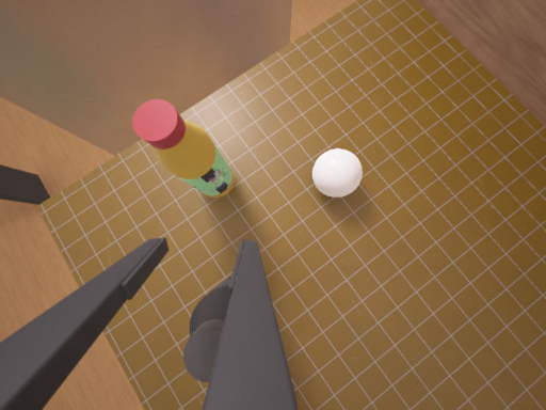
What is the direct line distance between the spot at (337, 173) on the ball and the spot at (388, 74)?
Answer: 199 mm
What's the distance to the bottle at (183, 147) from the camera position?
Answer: 159 mm
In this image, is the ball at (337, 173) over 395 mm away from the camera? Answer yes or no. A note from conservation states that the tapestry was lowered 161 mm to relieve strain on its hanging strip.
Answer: no
